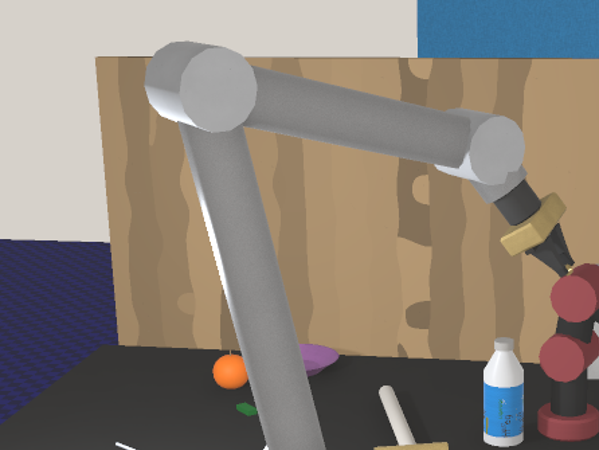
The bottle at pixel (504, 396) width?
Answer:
0.06 meters.
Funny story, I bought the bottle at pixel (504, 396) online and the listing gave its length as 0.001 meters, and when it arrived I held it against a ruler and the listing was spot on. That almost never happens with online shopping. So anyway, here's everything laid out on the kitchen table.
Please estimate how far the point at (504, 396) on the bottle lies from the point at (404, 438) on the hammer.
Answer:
0.16 meters.
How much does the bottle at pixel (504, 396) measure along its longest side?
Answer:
It looks closer to 0.17 meters, so I'd double-check that 0.001 meters.
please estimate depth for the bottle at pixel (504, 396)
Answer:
1.99 meters.
